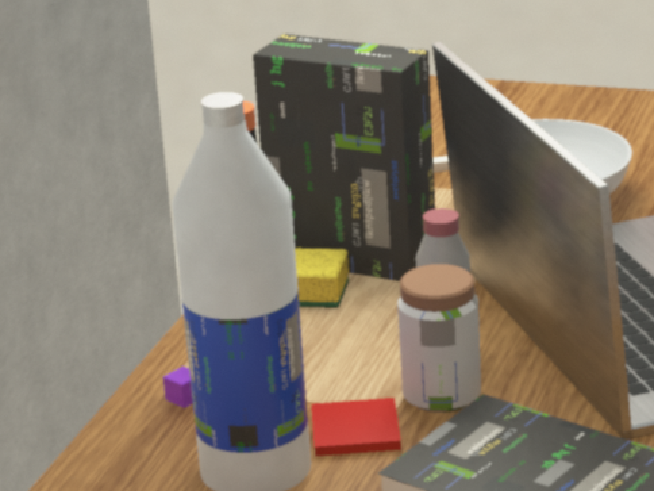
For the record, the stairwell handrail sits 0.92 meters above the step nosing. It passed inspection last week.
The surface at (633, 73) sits 4.71 meters from the camera.
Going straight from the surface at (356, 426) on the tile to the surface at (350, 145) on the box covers 0.32 meters.
